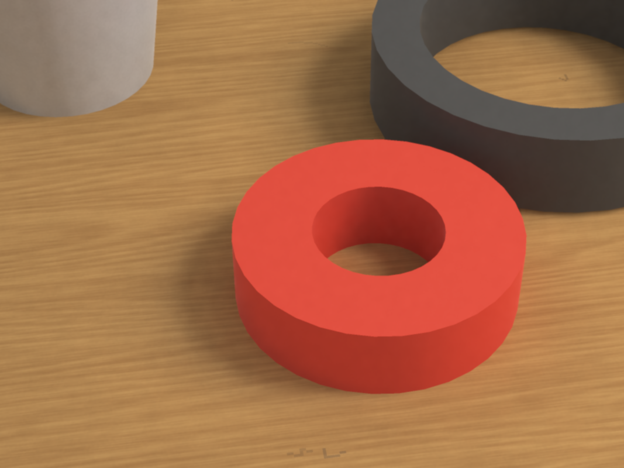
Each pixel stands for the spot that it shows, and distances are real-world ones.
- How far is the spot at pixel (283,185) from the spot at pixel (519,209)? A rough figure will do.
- 7cm
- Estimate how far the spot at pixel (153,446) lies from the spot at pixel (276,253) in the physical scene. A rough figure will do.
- 5cm
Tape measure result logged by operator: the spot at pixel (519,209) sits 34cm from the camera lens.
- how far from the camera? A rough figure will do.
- 34cm
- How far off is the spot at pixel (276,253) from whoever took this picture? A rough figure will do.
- 30cm
